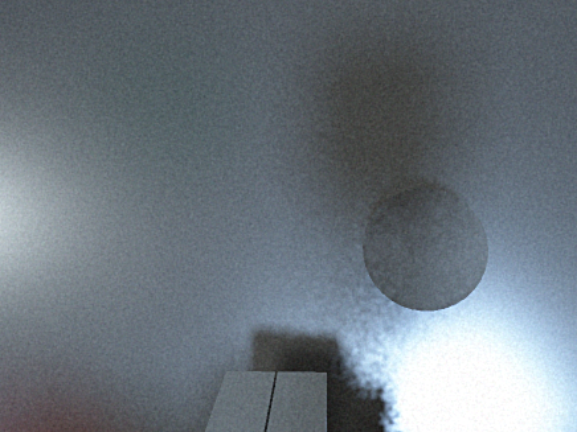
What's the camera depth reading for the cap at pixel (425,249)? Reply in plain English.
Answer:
80 mm.
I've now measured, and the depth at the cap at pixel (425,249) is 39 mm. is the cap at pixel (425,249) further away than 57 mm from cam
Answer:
Nope.
